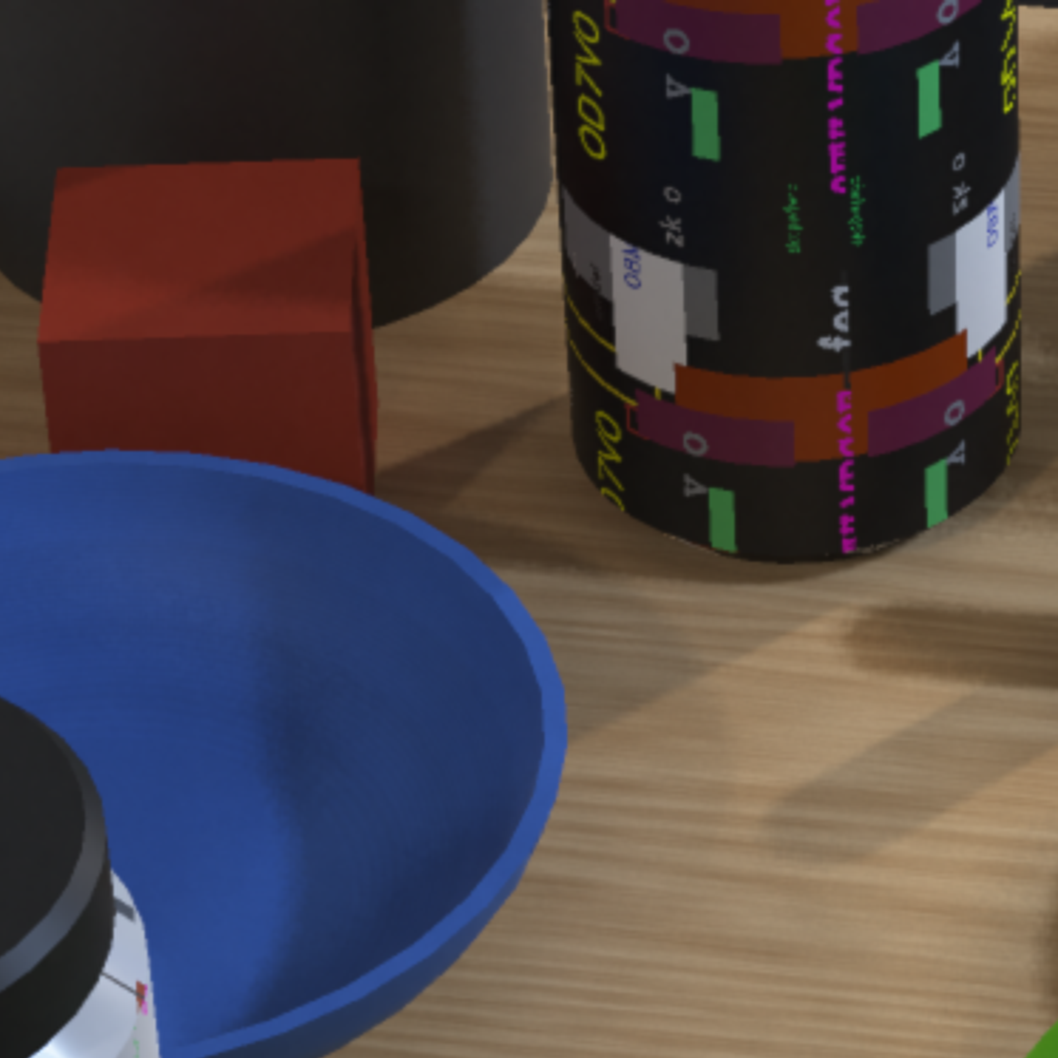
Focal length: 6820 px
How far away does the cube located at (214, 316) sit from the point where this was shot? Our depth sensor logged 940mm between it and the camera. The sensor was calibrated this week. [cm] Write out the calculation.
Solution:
Distance ≈ 94.0 cm (your figure)
So the depth is 94.0 cm.
